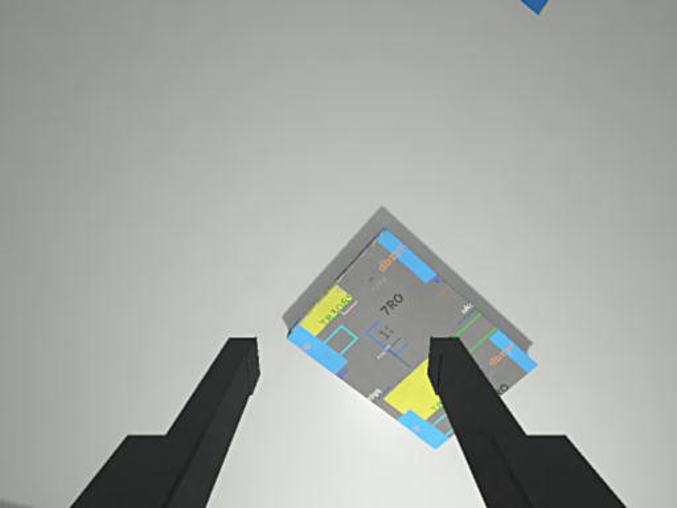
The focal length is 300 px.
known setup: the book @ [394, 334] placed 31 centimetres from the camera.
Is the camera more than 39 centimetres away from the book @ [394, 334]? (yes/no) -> No.
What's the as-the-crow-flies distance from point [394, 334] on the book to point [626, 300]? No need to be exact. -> The direct distance between point [394, 334] on the book and point [626, 300] works out to 25 centimetres.
